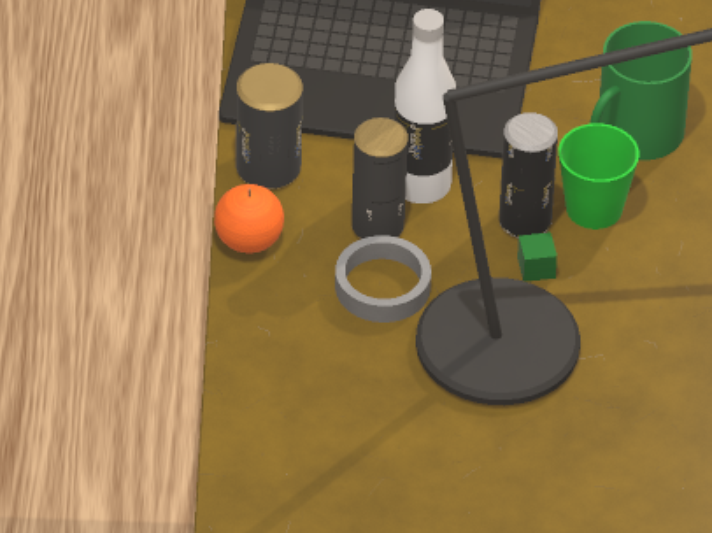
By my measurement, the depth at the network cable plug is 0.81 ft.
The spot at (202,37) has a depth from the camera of 21 ft.
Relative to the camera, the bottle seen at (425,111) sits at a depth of 17 ft.
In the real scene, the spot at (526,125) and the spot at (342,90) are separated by 1 ft, point to point.
